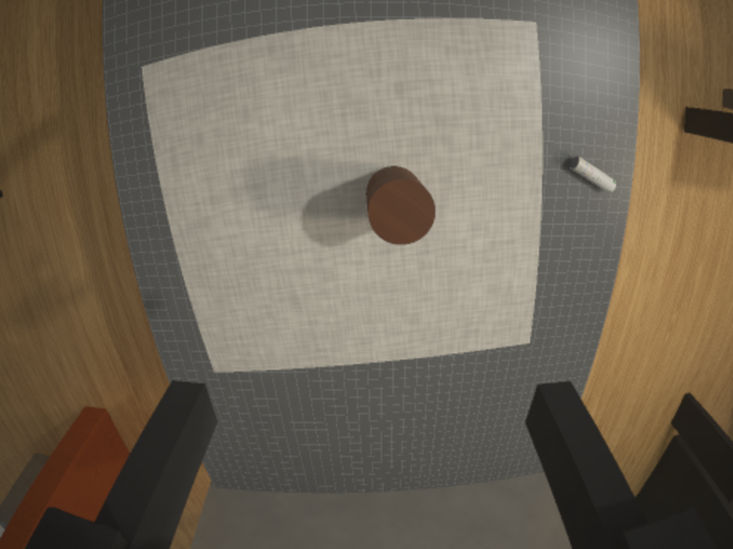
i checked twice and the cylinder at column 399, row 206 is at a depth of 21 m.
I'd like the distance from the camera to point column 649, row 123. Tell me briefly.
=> It's about 1.13 m away.
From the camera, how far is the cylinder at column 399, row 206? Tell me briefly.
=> That 21 m doesn't fit this picture. I'd estimate 0.35 m.
